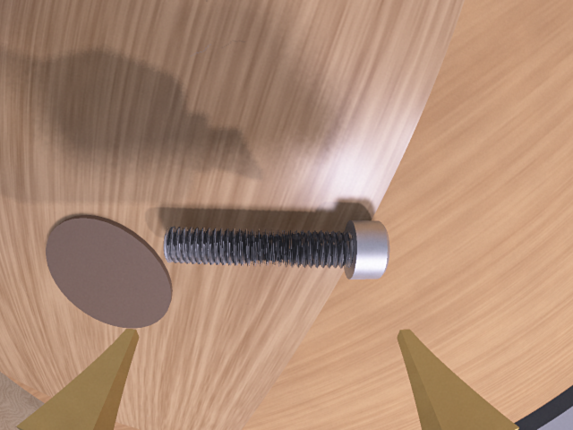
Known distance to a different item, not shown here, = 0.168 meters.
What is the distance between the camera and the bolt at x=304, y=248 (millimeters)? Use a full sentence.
Along the camera's viewing axis, the bolt at x=304, y=248 is 158 mm out.
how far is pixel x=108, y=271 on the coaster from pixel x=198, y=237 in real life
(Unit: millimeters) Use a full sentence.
Taking depth into account, pixel x=108, y=271 on the coaster and pixel x=198, y=237 are 80 mm apart.
